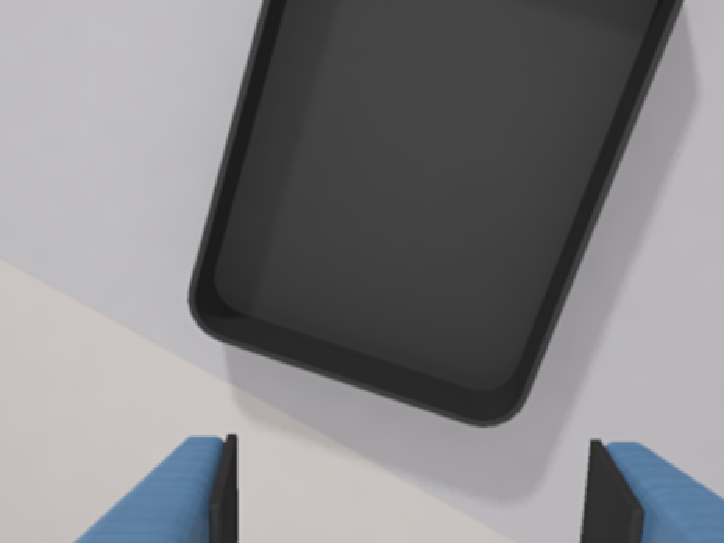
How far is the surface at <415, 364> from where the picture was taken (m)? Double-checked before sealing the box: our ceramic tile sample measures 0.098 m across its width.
0.43 m.
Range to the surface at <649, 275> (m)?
0.407 m.
